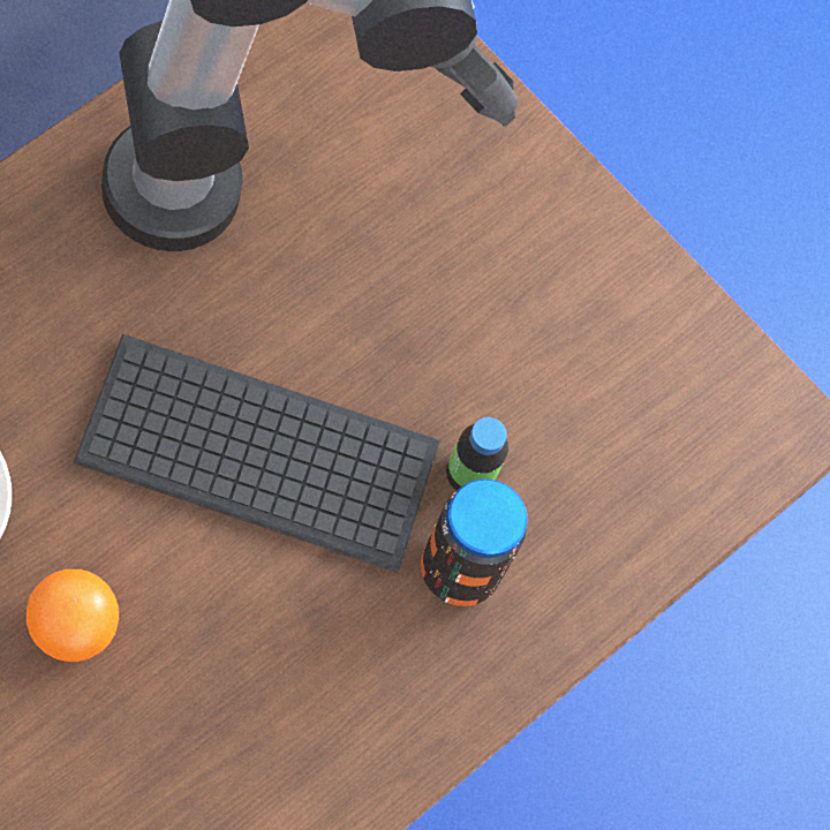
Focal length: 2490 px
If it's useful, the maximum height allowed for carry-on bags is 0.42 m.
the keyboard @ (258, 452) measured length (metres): 0.3
